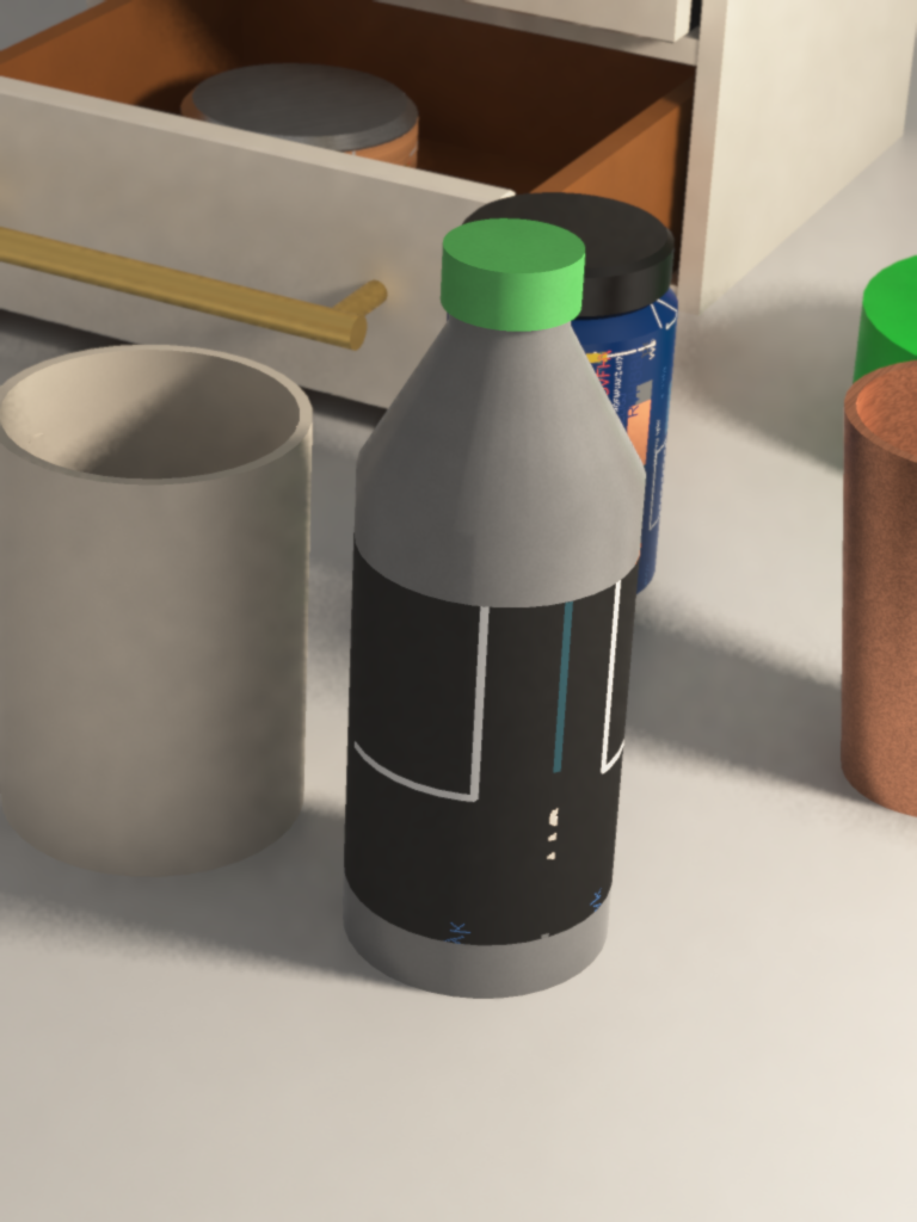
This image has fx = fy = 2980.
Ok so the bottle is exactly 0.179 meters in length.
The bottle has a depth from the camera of 0.636 meters.
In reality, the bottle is 0.063 meters wide.
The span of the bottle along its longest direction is 0.179 meters.
